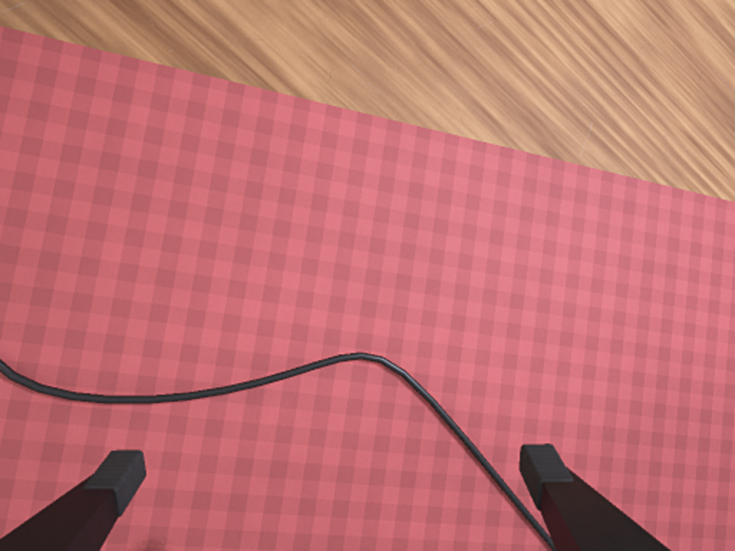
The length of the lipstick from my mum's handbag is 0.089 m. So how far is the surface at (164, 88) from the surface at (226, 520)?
~0.214 m

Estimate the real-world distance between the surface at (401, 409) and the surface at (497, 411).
~0.056 m

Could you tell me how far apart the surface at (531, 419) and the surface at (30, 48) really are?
~0.318 m

